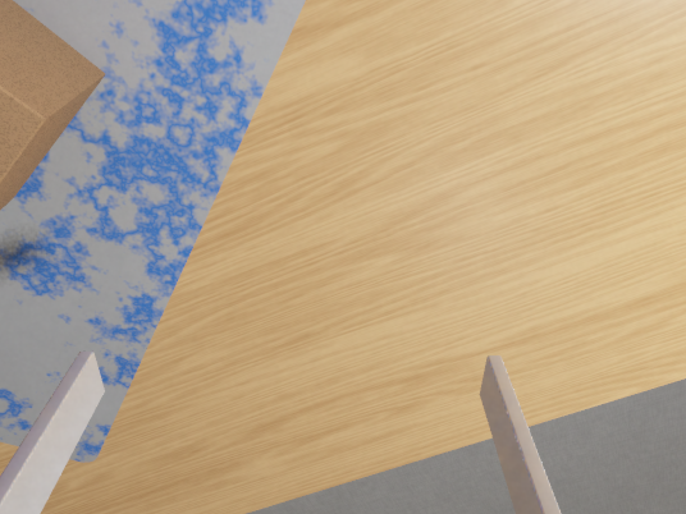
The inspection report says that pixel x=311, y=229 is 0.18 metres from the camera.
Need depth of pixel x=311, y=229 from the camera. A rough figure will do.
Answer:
The camera depth at pixel x=311, y=229 is 0.18 metres.
